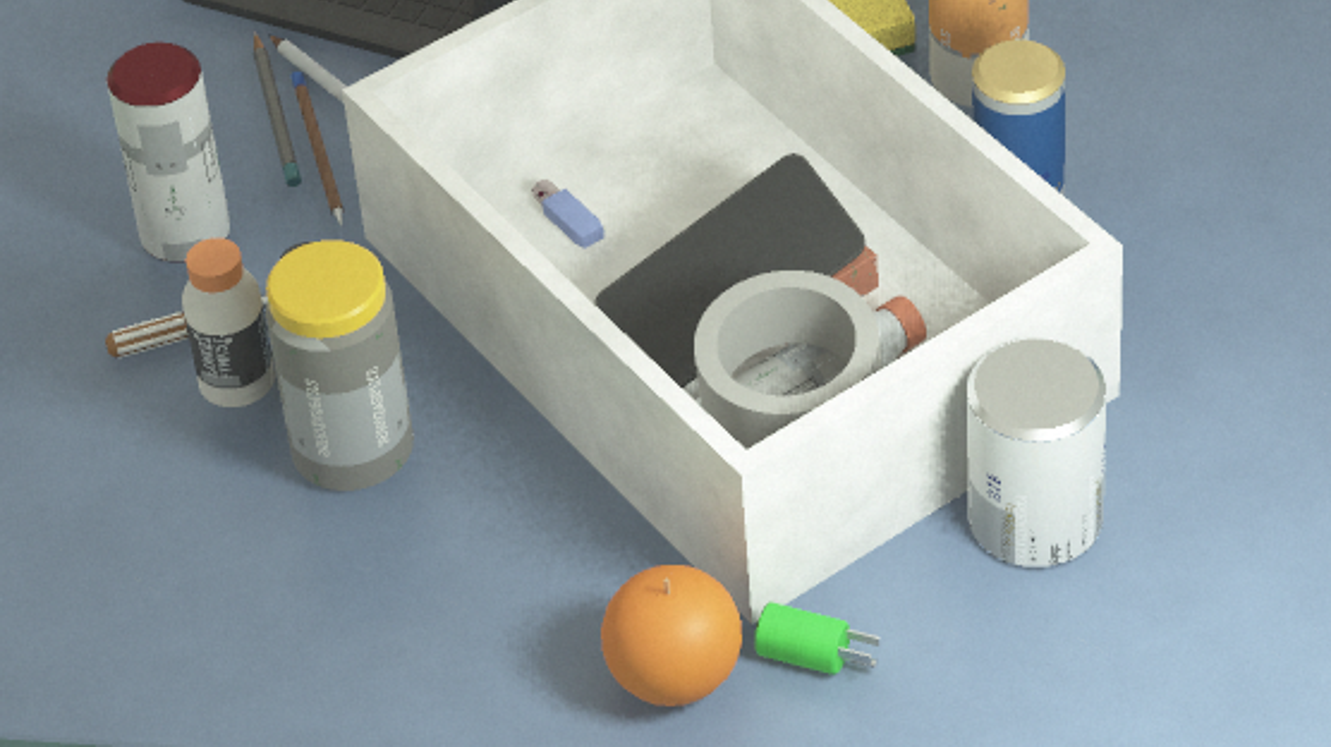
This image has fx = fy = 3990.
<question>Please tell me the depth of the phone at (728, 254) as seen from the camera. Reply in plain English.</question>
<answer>The phone at (728, 254) sits 2.27 m from the camera.</answer>
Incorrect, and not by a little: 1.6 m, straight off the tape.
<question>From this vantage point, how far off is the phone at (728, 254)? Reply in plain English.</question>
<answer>In camera coordinates, the phone at (728, 254) has a depth of 1.6 m.</answer>
